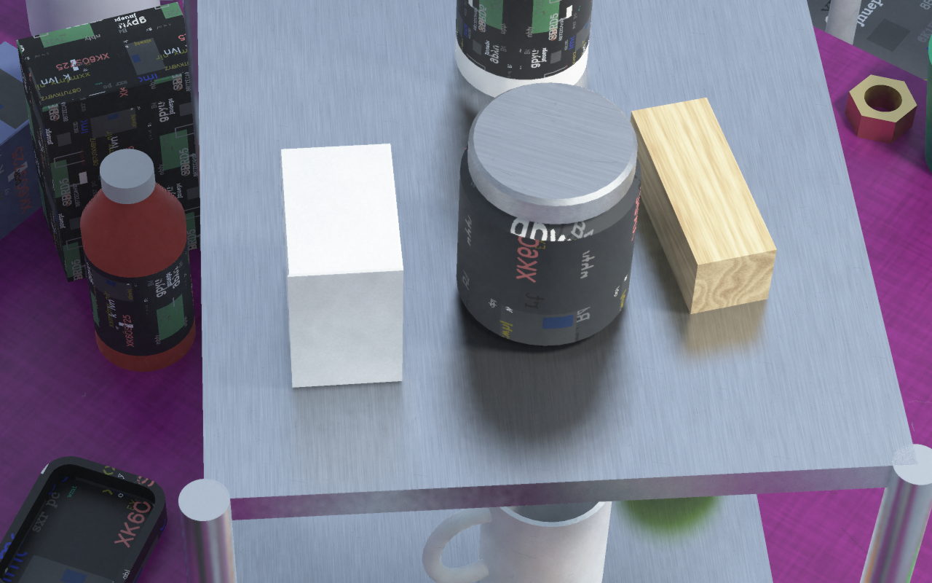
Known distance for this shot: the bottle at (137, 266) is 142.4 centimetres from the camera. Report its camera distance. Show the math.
Distance = 142.4 cm (given)
No estimate is needed, so the answer is 142.4 cm.
